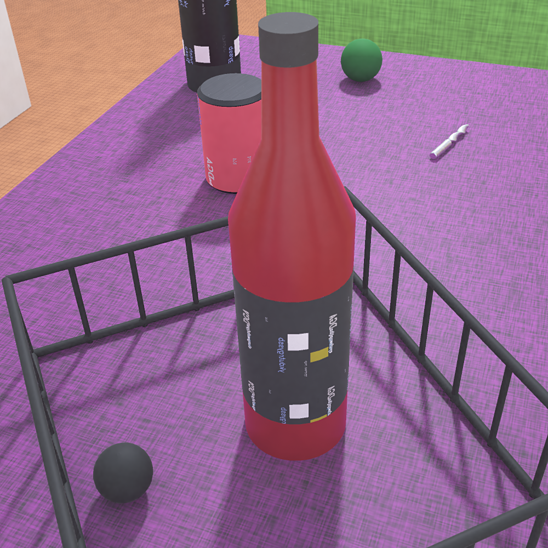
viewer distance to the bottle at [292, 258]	408 mm
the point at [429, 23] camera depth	1342 mm
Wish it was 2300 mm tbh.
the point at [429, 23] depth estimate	1342 mm
